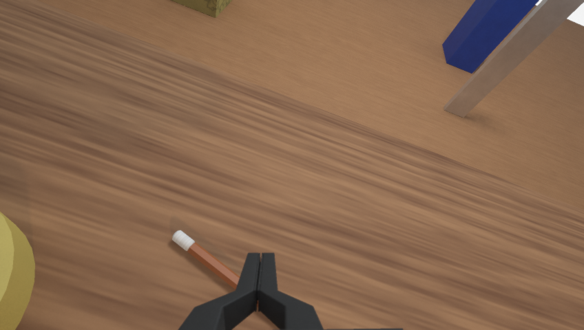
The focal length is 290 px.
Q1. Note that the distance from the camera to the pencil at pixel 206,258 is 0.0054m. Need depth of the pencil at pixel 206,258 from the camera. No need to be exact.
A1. I think there's been a mix-up: it looks like 0.18m, not 0.0054m.

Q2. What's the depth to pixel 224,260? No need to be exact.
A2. 0.19m

